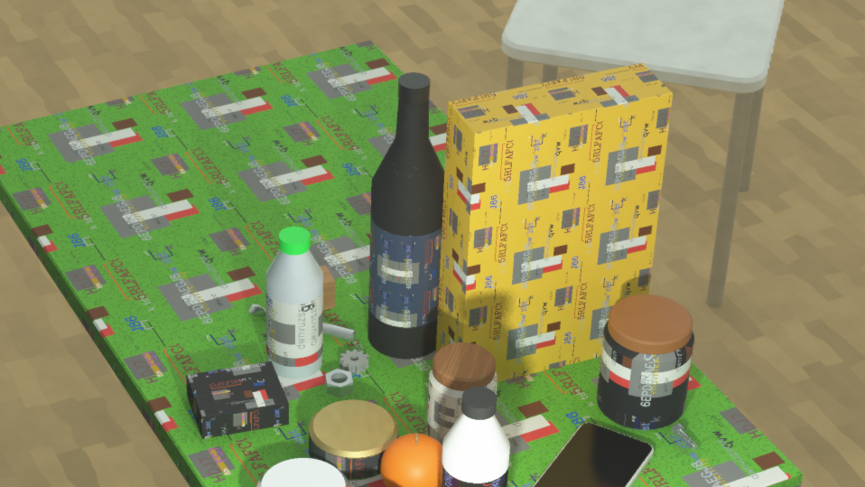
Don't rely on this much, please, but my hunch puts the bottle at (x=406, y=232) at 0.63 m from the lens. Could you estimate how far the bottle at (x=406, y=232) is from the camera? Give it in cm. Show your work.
Actual span: about 6.9 cm
Edge pixels: (370, 214), (441, 216)
Span in pixels = sqrt((441 - 370)^2 + (216 - 214)^2) = 71 px
Focal length: about 2190 px
Depth = focal length * actual span / span in pixels = 2190 * 6.9 / 71 = 212.8 cm
